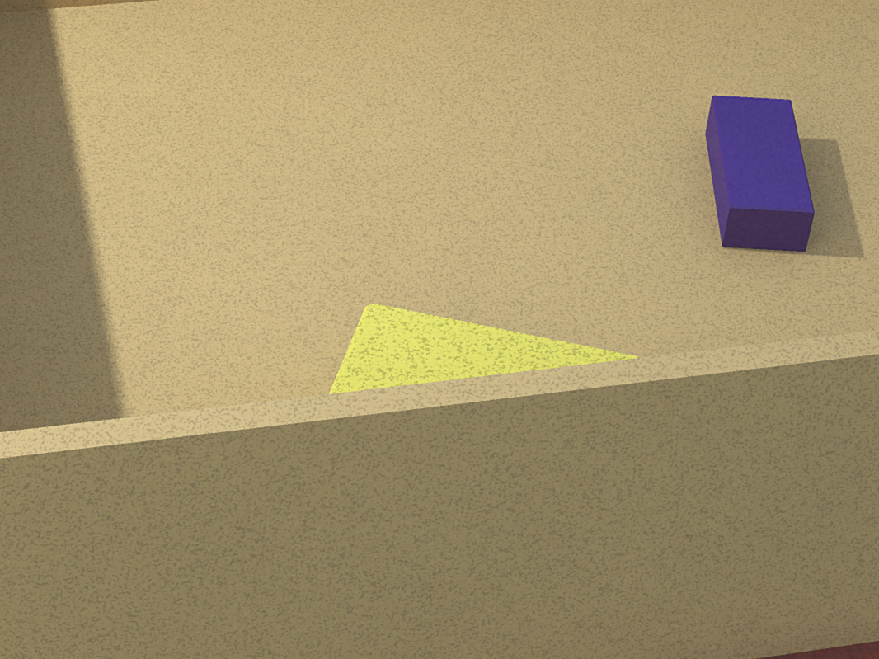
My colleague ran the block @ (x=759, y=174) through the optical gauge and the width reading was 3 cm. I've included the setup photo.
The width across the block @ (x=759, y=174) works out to 3 cm.
